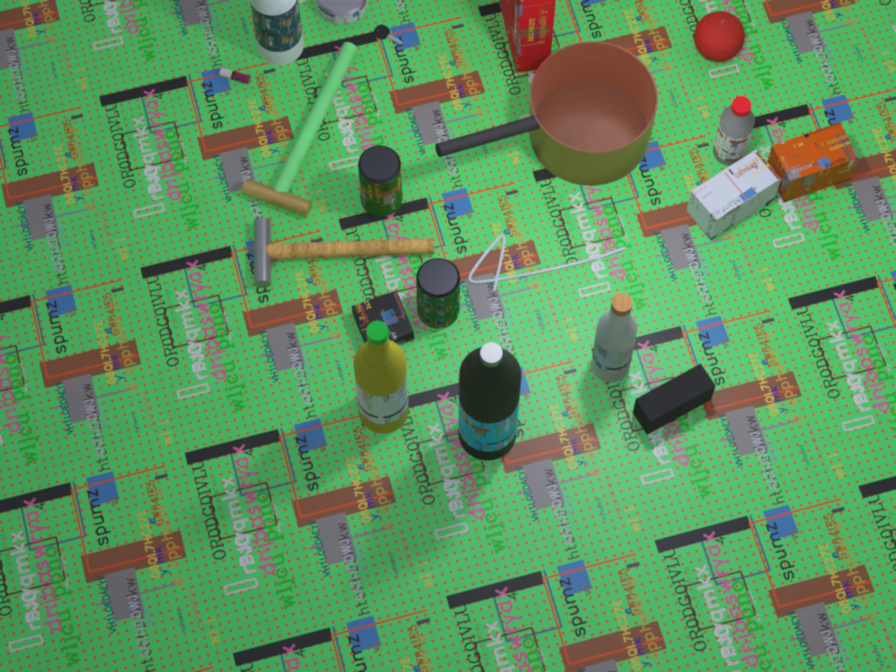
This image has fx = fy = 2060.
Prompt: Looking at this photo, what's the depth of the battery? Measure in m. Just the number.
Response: 3.33

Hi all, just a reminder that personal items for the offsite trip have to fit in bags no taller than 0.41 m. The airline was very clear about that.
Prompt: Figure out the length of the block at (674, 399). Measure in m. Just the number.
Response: 0.13

